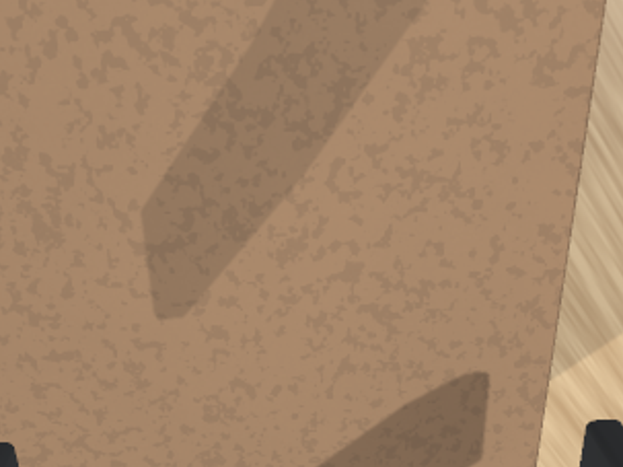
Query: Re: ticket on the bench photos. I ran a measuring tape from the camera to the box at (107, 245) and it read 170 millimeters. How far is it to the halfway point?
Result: 85 millimeters
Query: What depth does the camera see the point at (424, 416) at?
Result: 193 millimeters
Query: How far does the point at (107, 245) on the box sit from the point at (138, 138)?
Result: 28 millimeters
